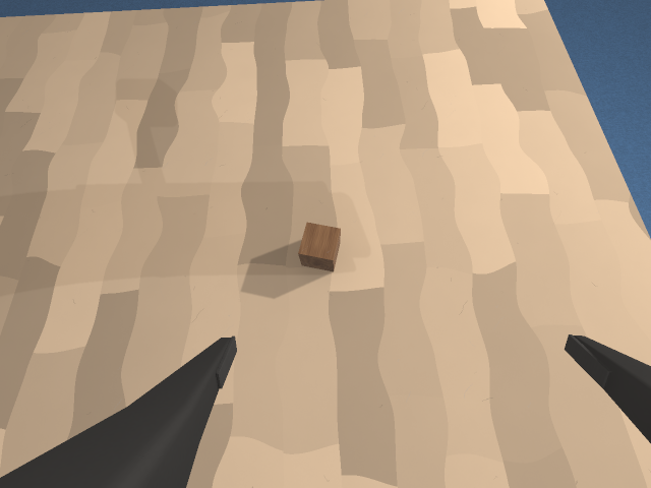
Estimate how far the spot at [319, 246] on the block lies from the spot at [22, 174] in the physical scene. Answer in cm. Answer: 24.6 centimetres
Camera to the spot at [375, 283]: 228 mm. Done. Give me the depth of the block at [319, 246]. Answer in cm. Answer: 21.5 centimetres
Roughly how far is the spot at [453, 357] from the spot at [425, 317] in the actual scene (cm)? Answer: 2.8 centimetres
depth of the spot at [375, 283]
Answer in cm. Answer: 22.8 centimetres
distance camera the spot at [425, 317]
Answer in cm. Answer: 21.8 centimetres
